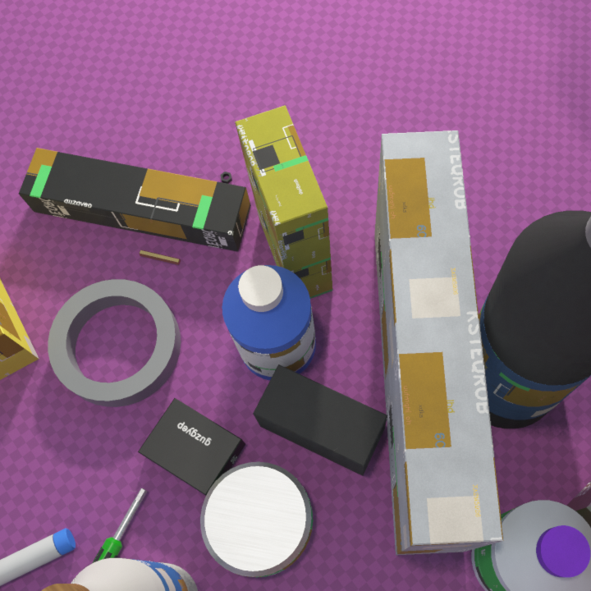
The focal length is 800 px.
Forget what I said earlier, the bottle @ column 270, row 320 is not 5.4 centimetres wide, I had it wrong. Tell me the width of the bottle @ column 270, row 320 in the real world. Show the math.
Distance ≈ 58.6 cm
Endpoints: (229, 330), (311, 312)
Apparent span = √((311 − 229)² + (330 − 312)²) = 84 px
True span = distance × apparent span ÷ focal length = 58.6 × 84 ÷ 800 = 6.2 cm
